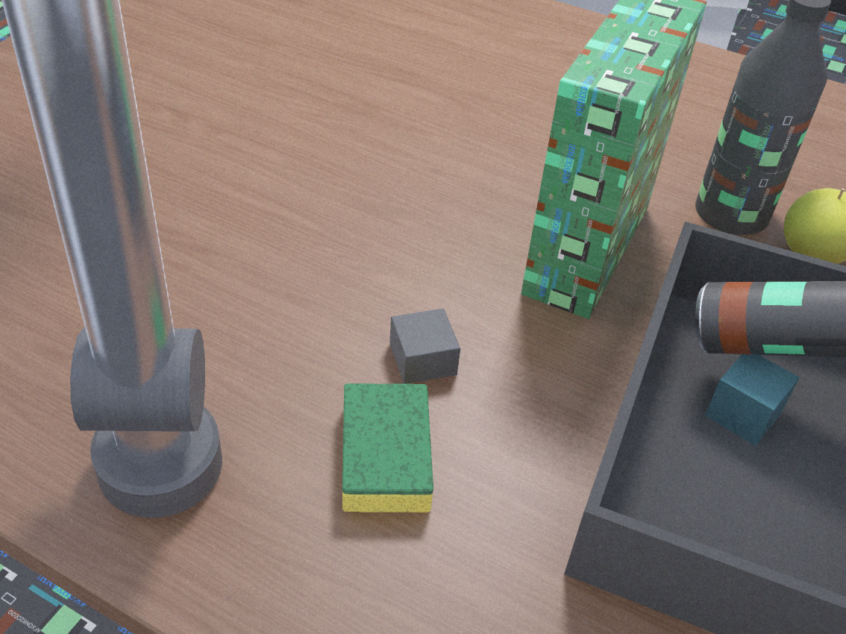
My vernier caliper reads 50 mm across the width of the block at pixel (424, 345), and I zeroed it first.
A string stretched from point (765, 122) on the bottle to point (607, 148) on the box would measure 195 mm.
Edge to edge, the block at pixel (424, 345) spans 50 mm.
